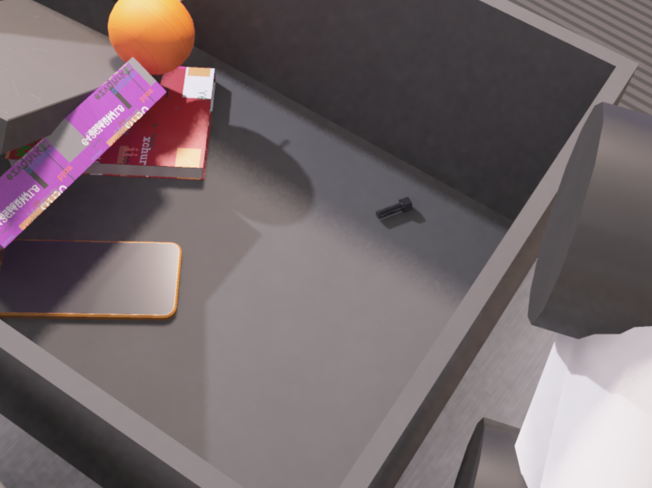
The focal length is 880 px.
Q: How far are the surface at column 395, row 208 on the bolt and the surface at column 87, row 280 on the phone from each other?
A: Somewhere around 271 millimetres.
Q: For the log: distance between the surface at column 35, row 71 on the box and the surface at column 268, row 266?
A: That's roughly 246 millimetres.
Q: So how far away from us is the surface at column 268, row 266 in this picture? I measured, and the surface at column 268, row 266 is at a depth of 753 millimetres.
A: Depth: 753 millimetres.
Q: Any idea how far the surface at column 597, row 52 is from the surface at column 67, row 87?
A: I get 402 millimetres.
